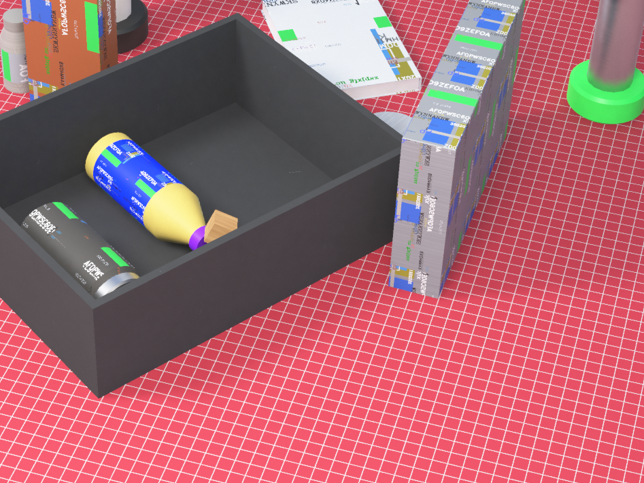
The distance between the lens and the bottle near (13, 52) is 1.99 meters.
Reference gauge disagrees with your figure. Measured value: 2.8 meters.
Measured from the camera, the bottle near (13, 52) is 2.8 meters away.
